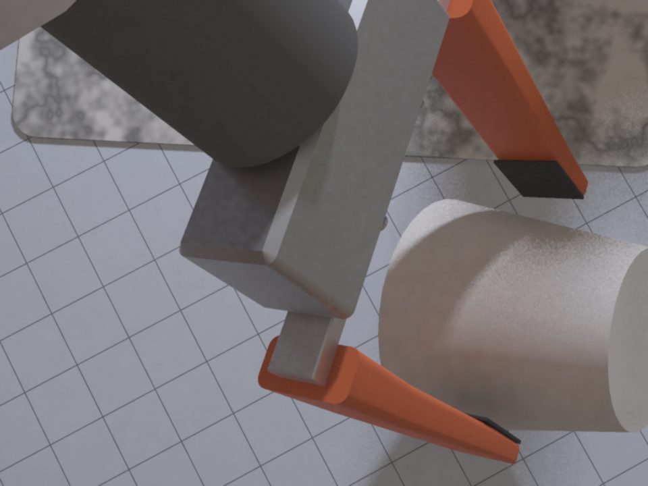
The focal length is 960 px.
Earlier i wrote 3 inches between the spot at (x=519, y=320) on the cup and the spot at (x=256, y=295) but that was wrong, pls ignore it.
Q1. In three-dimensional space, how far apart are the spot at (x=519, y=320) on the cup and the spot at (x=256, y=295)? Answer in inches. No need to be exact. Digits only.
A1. 4

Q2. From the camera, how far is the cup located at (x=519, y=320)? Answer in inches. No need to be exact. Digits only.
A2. 12

